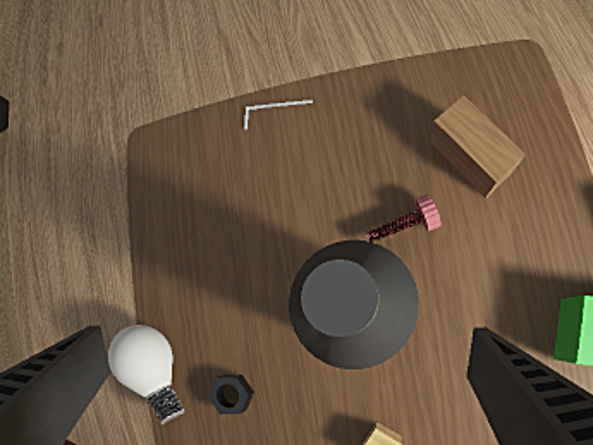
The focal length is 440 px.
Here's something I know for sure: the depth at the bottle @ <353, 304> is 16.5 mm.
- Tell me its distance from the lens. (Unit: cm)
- That 16.5 mm doesn't fit this picture. I'd estimate 16.5cm.
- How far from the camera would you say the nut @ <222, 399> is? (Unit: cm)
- roughly 35.7cm
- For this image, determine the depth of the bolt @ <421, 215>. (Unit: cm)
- roughly 34.3cm
